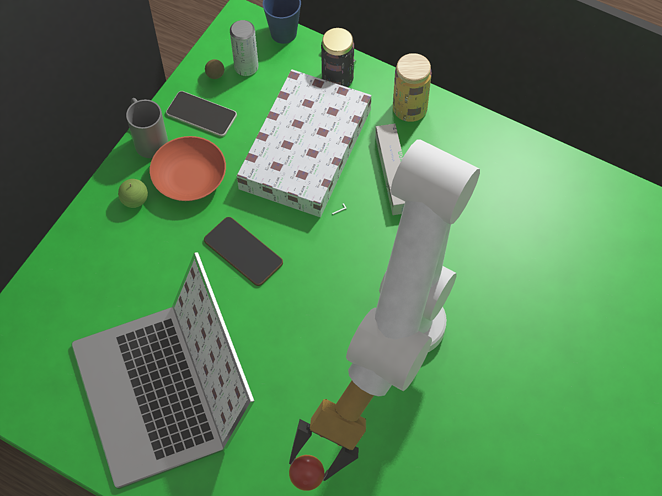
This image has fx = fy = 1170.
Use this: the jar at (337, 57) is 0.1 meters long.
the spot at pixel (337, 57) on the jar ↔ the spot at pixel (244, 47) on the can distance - 0.16 meters
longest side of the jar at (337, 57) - 0.1 meters
